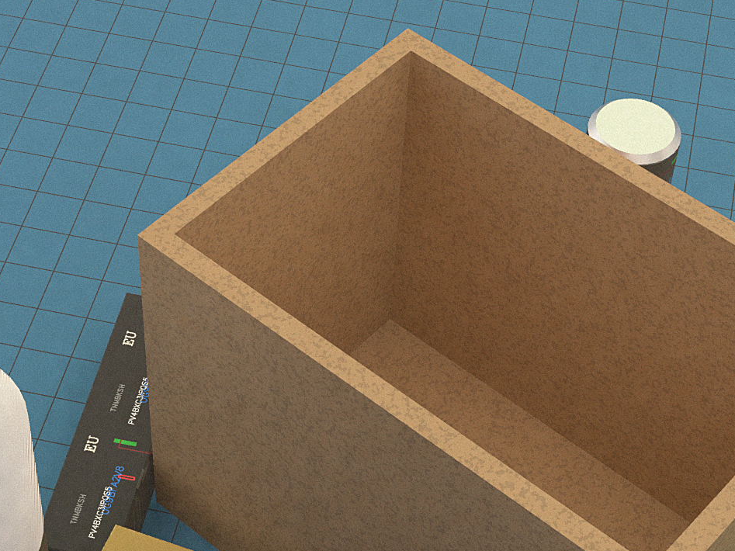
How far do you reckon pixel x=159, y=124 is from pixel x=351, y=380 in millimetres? 458 millimetres.
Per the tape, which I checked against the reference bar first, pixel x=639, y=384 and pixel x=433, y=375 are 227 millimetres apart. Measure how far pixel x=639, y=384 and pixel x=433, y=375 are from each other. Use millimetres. 227 millimetres.
